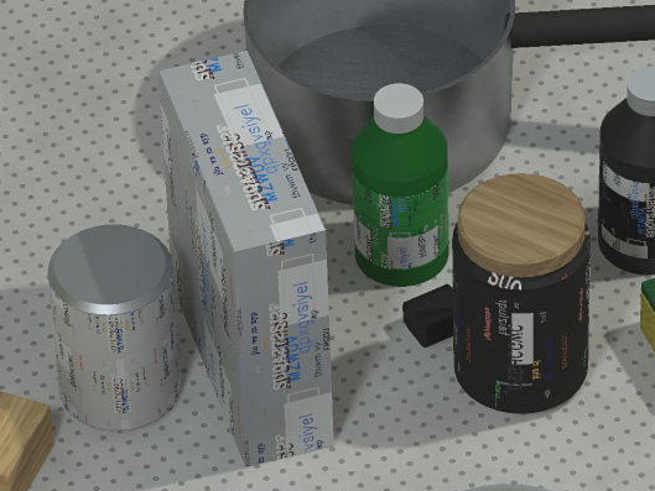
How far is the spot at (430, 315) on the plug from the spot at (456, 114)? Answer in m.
roughly 0.14 metres
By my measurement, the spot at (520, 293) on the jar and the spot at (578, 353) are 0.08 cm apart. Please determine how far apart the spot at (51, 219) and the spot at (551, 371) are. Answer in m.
roughly 0.35 metres
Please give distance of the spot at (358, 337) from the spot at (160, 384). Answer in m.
roughly 0.14 metres
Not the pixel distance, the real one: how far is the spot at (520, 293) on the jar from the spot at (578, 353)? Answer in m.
About 0.08 metres, going by the photo. Is 0.08 cm a typo?
